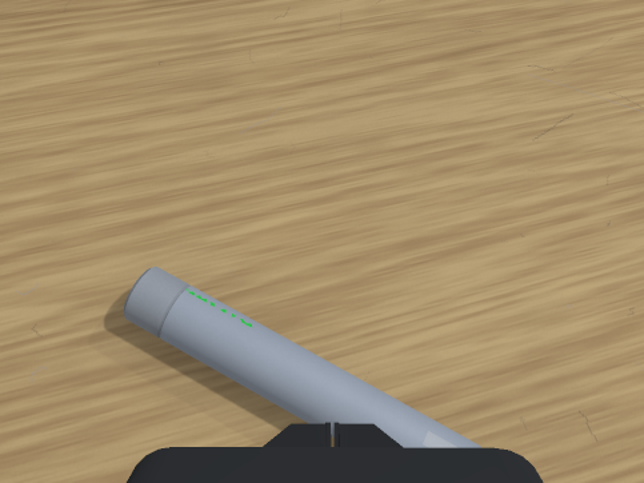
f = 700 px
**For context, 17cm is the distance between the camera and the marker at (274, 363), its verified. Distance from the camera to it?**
17cm

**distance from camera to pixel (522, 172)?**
roughly 22.4cm

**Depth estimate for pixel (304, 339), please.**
roughly 19cm

